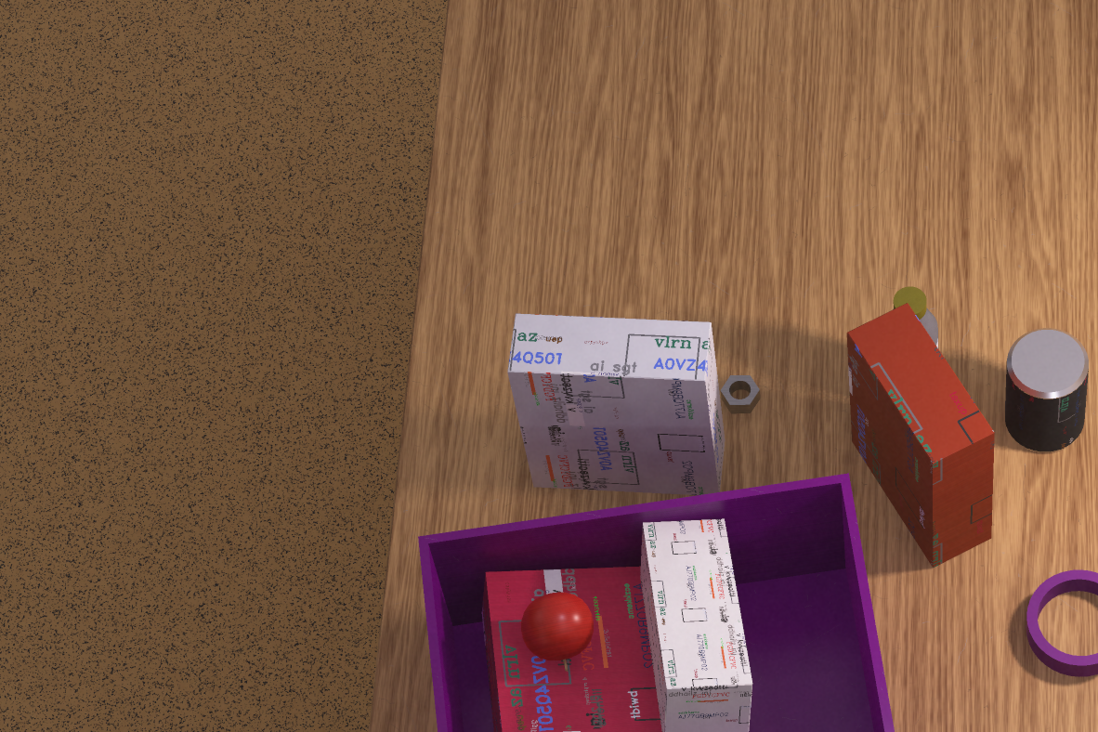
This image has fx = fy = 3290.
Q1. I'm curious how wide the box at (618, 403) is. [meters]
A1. About 0.19 m

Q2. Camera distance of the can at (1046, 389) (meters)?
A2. About 2.97 m

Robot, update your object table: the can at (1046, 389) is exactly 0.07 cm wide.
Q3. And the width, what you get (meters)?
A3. 0.07 cm can't be right. It looks like about 0.07 m.

